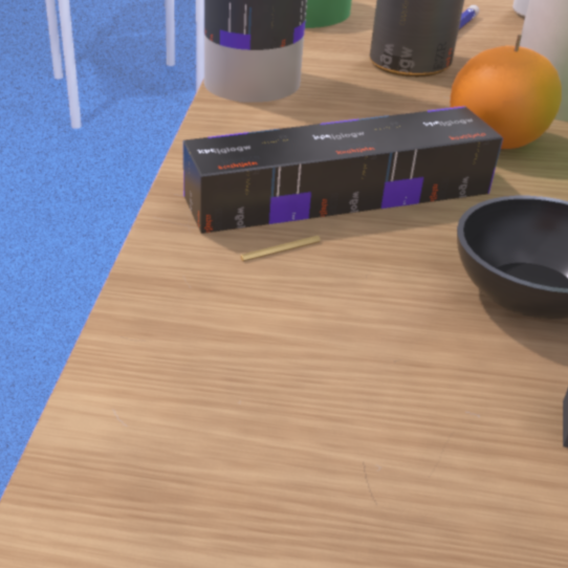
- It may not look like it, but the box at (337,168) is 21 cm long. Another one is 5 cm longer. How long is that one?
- 26 cm.
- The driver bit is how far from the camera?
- 51.5 cm.
